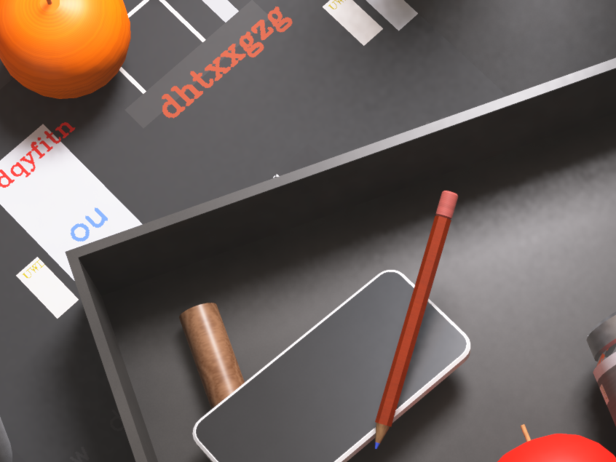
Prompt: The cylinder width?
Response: Approximately 22 mm.

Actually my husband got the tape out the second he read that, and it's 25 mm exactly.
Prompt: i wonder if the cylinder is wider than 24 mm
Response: Yes.

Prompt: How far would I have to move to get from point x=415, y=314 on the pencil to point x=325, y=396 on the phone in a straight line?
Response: Approximately 78 mm.

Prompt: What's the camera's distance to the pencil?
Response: Approximately 1021 mm.

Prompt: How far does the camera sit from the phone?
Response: Approximately 1038 mm.

